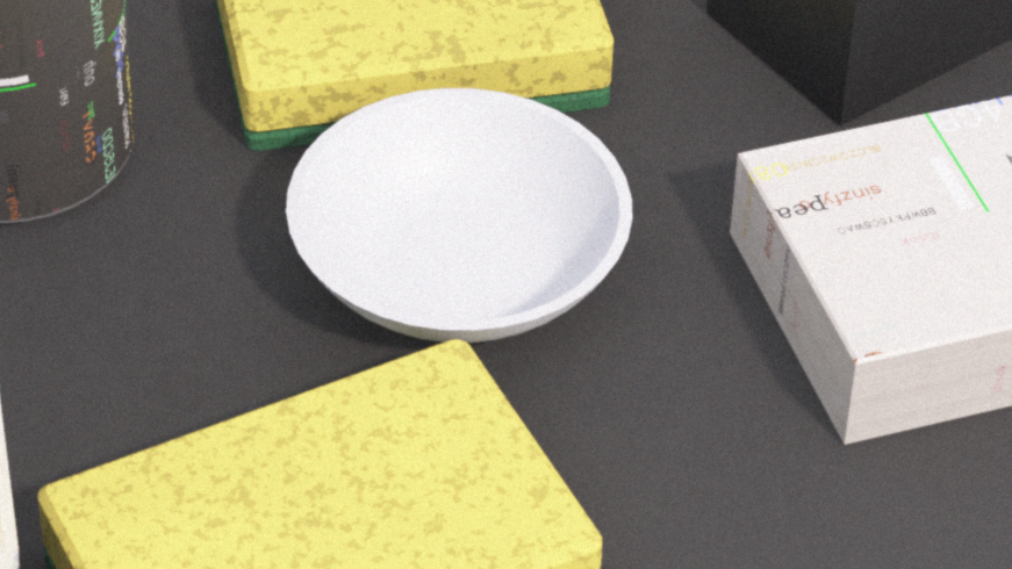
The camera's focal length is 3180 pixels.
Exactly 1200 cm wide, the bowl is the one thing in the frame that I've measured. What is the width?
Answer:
It looks closer to 8.5 cm, so I'd double-check that 1200 cm.
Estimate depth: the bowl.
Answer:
81.5 cm
